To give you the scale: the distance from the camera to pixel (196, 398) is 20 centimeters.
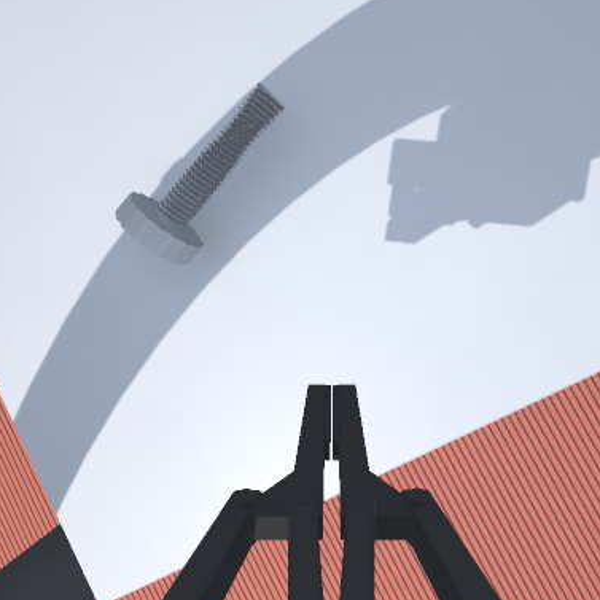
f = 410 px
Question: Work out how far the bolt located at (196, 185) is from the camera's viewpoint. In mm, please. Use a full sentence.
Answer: The bolt located at (196, 185) is at a depth of 168 mm.

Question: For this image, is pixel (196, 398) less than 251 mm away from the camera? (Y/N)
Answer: Y.

